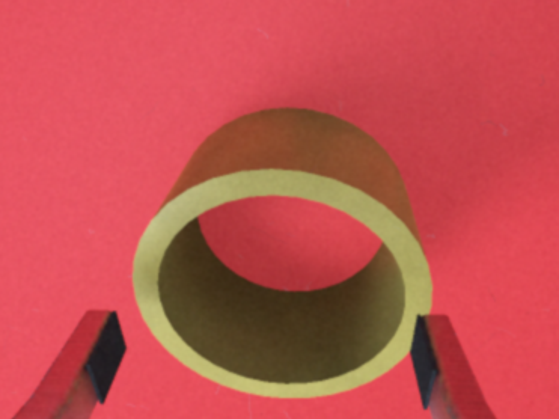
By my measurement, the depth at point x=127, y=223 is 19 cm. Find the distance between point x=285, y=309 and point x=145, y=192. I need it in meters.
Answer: Around 0.074 metres
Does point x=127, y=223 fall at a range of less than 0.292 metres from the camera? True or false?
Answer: True
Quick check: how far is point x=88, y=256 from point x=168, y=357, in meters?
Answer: Around 0.067 metres
